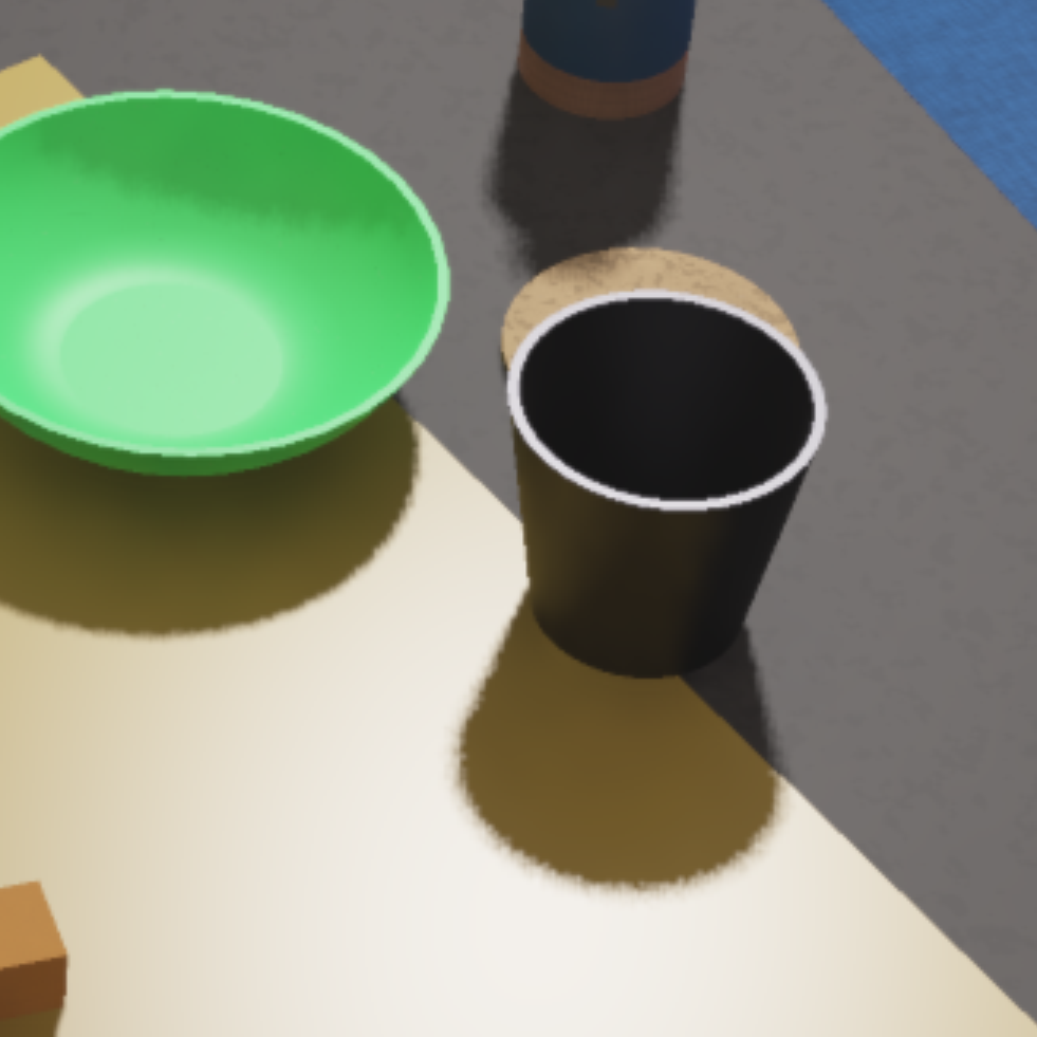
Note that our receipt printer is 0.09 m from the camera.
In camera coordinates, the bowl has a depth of 1.76 m.
